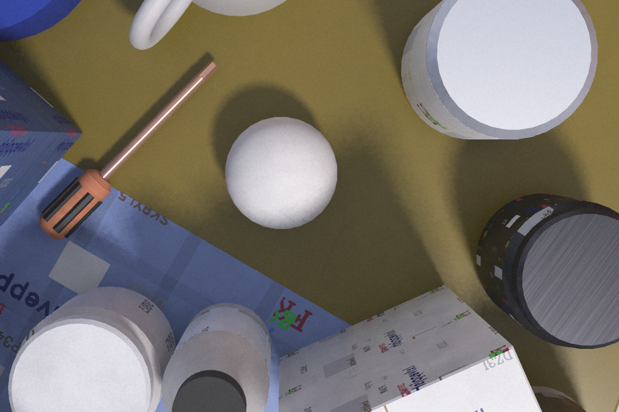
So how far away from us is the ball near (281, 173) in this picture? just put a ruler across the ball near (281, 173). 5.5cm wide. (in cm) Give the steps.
Physical size ≈ 5.5 cm (your figure)
Opposite edges: (225, 172), (336, 172)
Size in pixels = 336 − 225 = 111 px
Focal length ≈ 1090 px
Depth = focal length × physical size / size in pixels = 1090 × 5.5 / 111 = 54.0 cm
